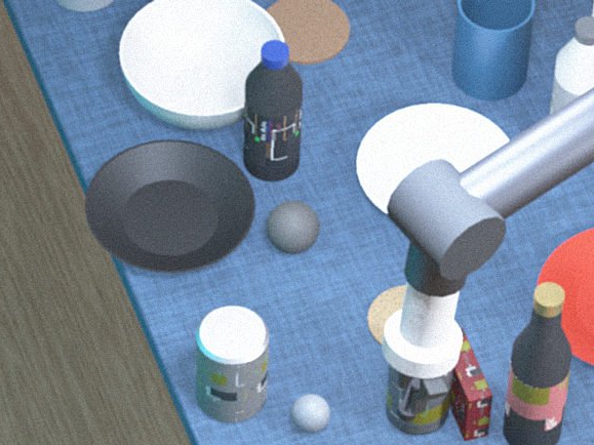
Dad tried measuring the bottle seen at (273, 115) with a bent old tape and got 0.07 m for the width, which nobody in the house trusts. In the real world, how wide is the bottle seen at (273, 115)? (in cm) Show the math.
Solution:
Depth ≈ 408.3 cm
Opposite edges: (244, 110), (300, 111)
Size in pixels = √((300 - 244)² + (111 - 110)²) = 56 px
Focal length ≈ 3860 px
Actual size = depth × size in pixels / focal length = 408.3 × 56 / 3860 = 5.9 cm
